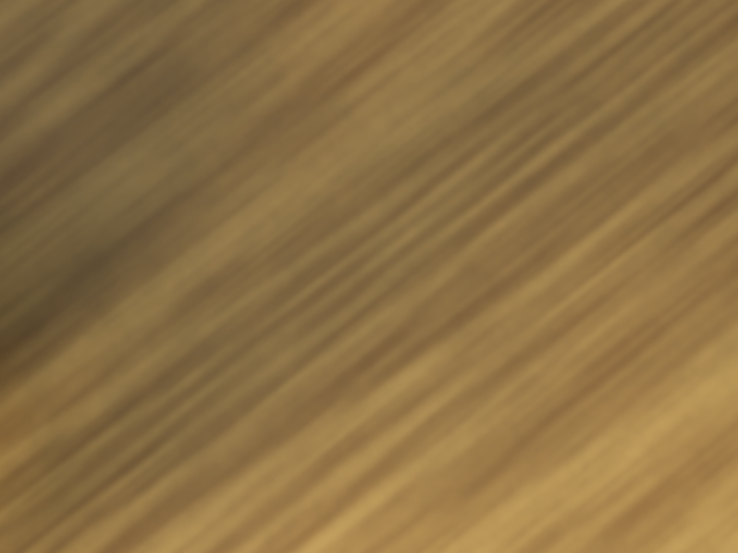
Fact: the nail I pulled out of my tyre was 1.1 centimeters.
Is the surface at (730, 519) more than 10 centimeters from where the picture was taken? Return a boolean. True
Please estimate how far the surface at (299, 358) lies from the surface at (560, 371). Approximately 2.2 centimeters.
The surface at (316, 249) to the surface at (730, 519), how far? Approximately 4 centimeters.
